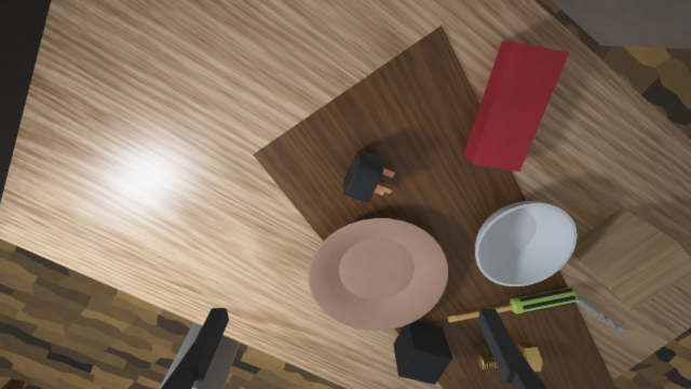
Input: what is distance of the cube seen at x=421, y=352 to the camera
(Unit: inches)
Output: Its depth is about 16 inches.
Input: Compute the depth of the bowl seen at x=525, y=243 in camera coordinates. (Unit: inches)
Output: 15.6 inches or so.
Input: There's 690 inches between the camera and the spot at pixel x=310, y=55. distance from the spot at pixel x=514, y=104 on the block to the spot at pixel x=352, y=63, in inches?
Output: I'd say 6 inches.
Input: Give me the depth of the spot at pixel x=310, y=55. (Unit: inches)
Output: 690 inches can't be right. It looks like about 12.4 inches.
